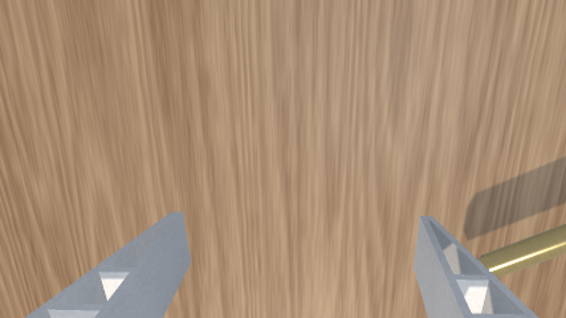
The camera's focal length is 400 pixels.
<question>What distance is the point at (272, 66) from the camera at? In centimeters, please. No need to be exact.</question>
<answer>15</answer>
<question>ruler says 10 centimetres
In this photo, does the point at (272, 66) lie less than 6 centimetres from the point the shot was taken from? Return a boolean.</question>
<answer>false</answer>
